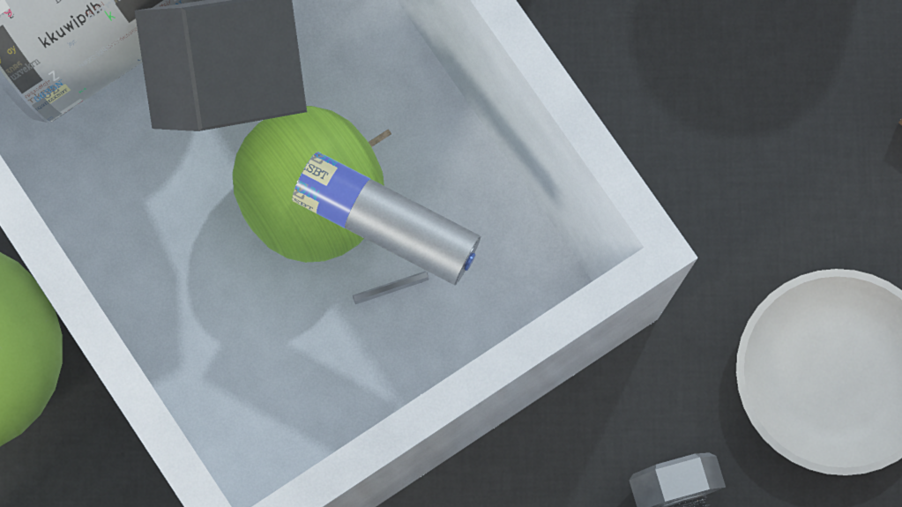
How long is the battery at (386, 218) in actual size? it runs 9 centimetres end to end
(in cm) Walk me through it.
Real size = 9.0 cm (your figure)
Answer: 9.0 cm
